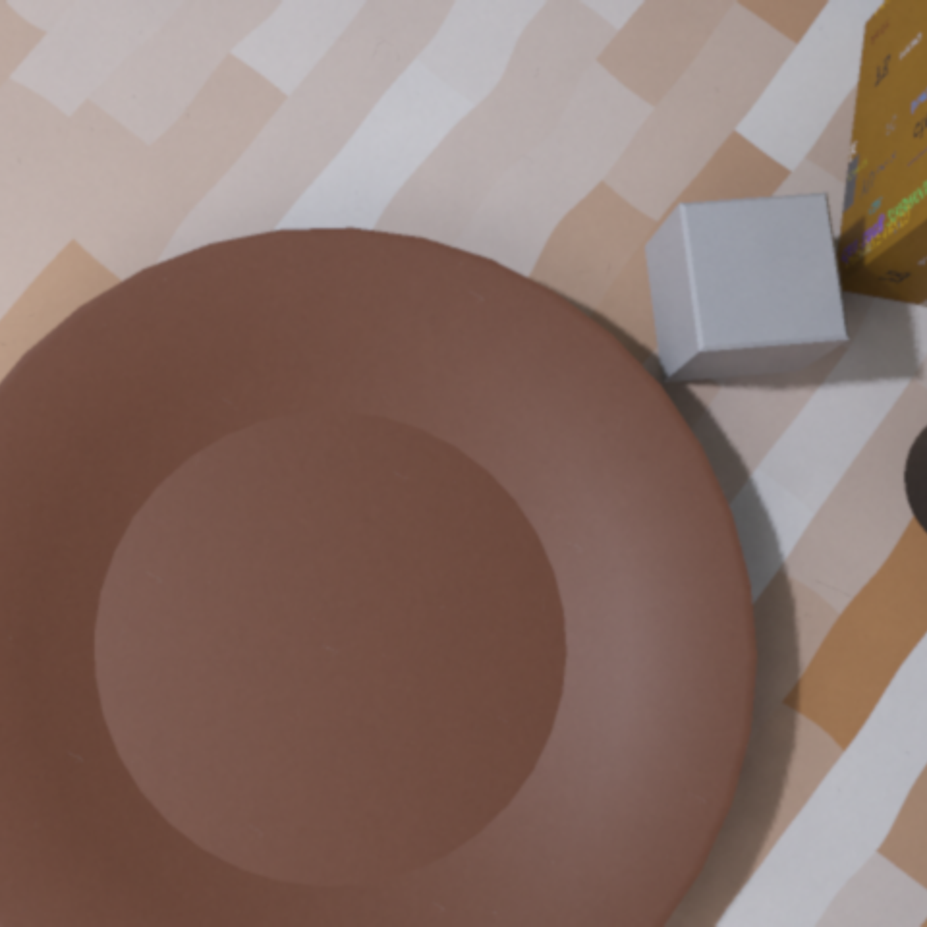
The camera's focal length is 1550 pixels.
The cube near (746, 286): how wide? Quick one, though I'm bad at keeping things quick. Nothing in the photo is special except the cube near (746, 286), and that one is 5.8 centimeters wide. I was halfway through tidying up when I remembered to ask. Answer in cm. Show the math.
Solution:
Physical span ≈ 5.8 cm, as given
No estimate is needed, so the answer is 5.8 cm.
